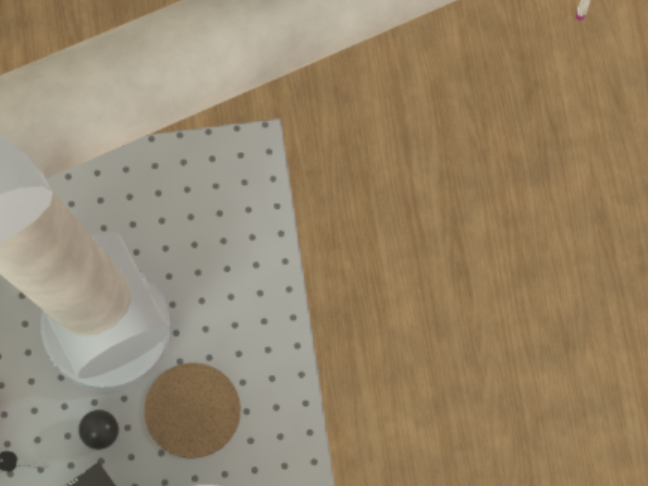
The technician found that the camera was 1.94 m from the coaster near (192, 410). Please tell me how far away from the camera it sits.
1.94 m
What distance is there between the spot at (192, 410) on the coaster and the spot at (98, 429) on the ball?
0.11 m
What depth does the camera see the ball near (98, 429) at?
1.89 m
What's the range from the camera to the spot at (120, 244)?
1.85 m
